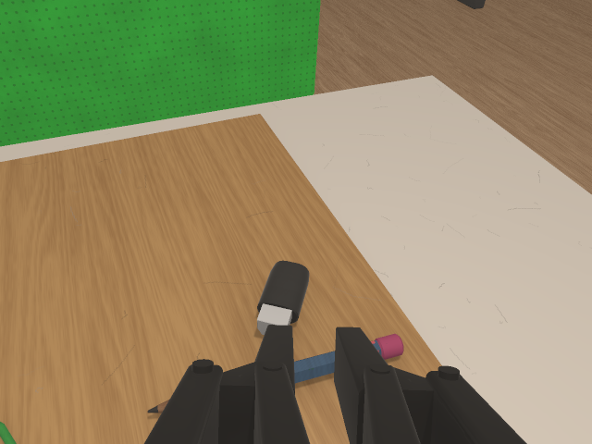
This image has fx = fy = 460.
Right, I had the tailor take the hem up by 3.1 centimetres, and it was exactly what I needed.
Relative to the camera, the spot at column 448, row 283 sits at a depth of 26.3 centimetres.
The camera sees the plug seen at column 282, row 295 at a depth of 23.1 centimetres.
